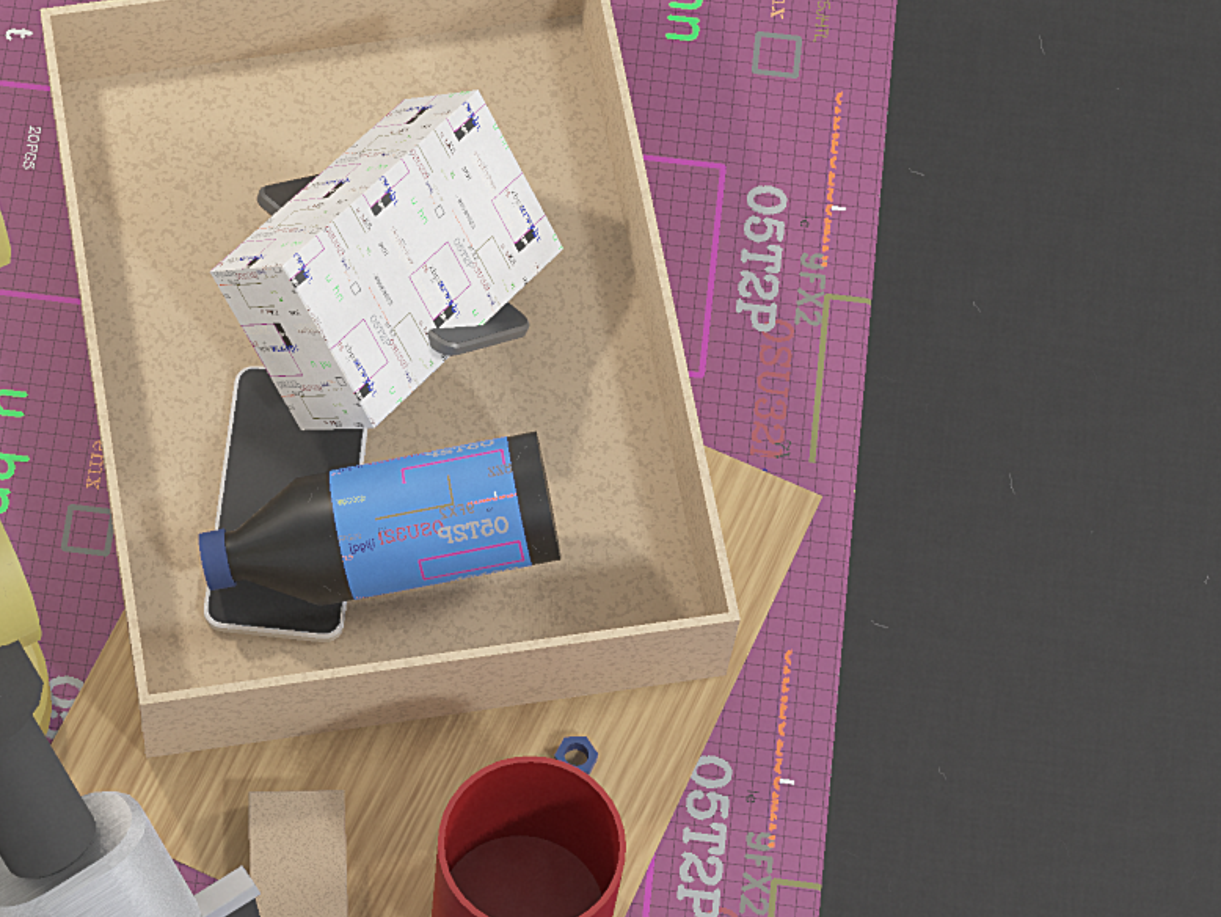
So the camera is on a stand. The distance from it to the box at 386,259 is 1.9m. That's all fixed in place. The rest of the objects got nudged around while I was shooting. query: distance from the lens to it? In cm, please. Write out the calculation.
Depth = 190.0 cm, as given
Answer: 190.0 cm
